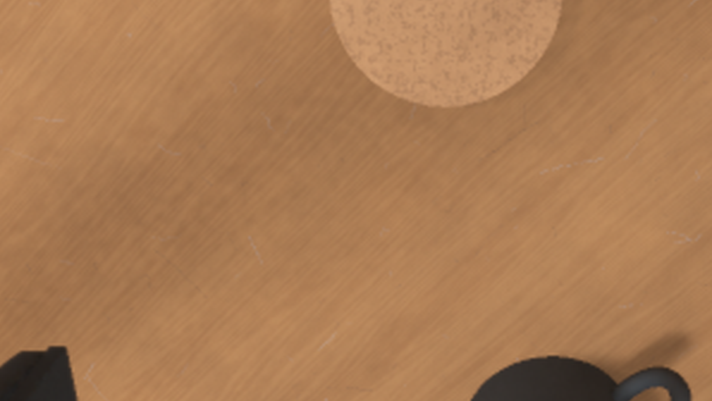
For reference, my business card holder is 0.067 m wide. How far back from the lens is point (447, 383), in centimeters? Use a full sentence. Measured from the camera, point (447, 383) is 44 centimeters away.
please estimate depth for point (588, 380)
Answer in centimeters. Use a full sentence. The z-distance from the camera to point (588, 380) is 41.2 centimeters.
